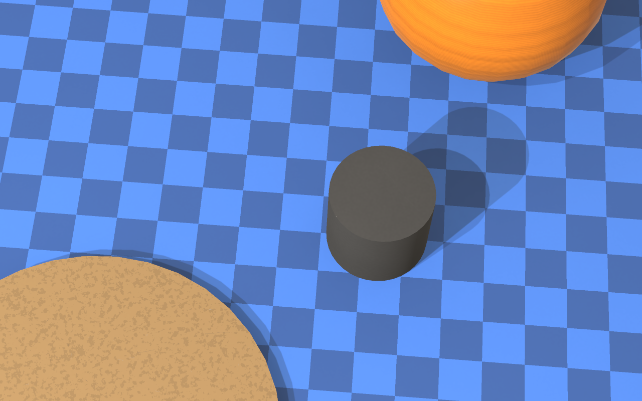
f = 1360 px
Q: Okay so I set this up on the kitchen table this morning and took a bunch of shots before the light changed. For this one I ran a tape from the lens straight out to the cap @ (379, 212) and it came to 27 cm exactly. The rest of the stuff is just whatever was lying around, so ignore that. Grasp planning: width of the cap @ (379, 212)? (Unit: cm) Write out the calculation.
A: Distance from the camera = 27.0 cm (from the question)
Edges: (328, 206), (431, 219)
Apparent span = √((431 − 328)² + (219 − 206)²) = 104 px
Actual span = distance from the camera × apparent span / focal length = 27.0 × 104 / 1360 = 2.1 cm
